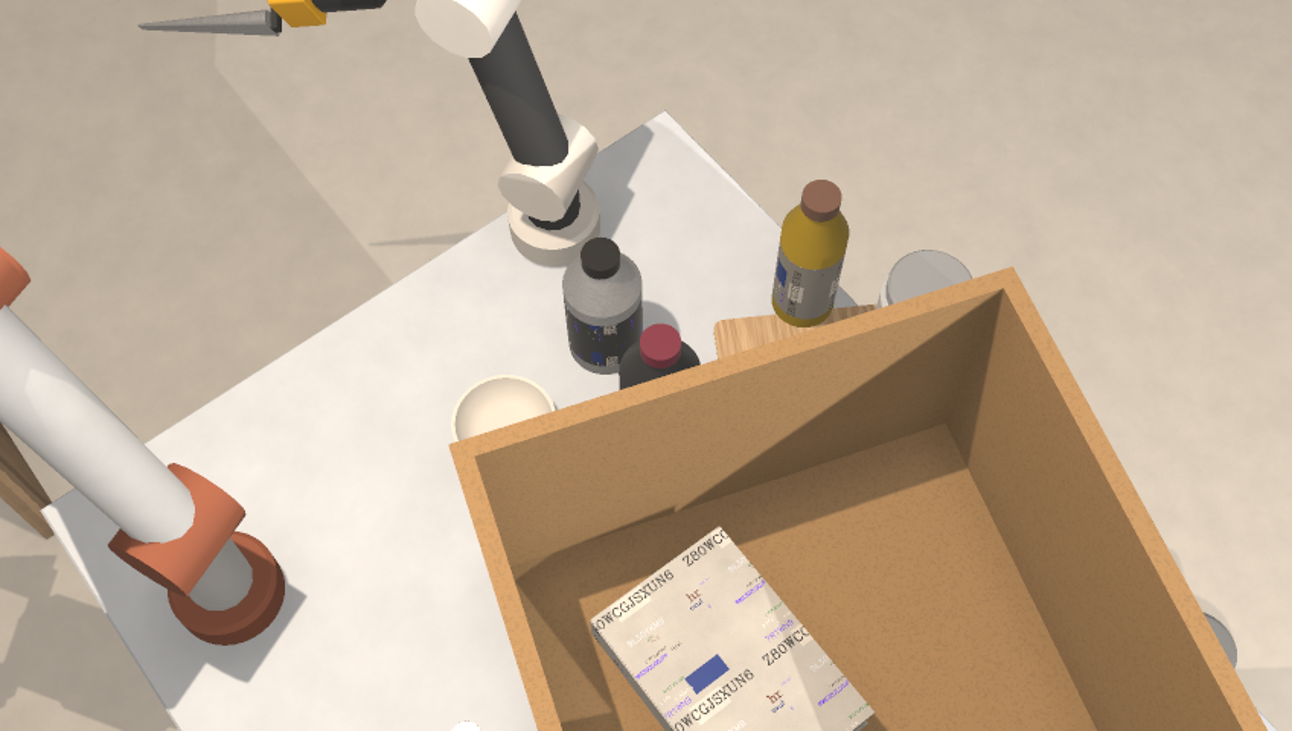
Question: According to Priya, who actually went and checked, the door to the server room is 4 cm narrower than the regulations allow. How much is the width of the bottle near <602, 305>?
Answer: 6 cm

